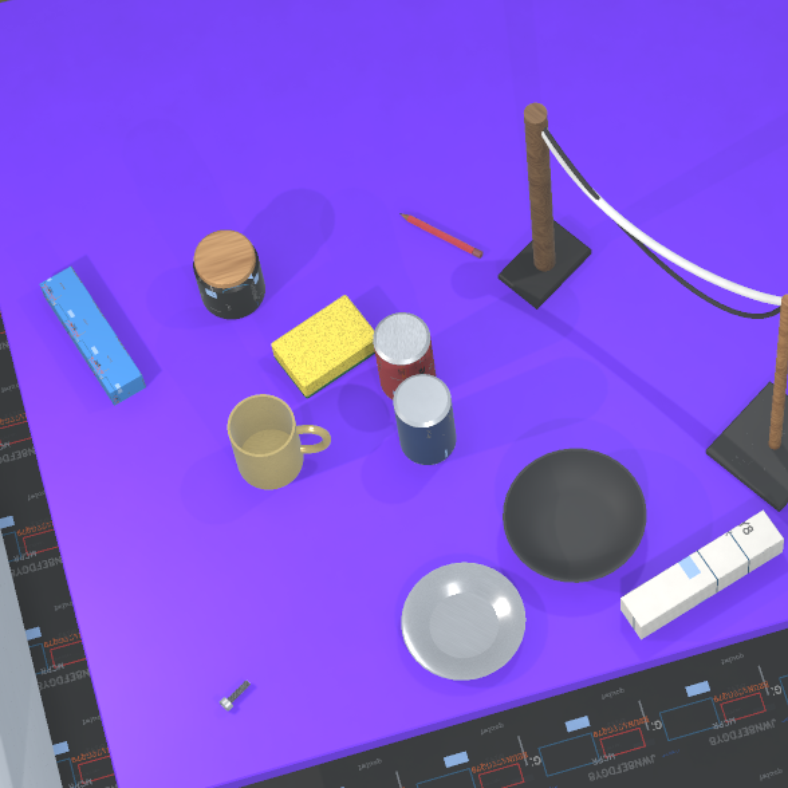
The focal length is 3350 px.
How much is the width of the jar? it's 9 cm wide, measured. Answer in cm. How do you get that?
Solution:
Actual span ≈ 9.0 cm, as given
So the width is 9.0 cm.
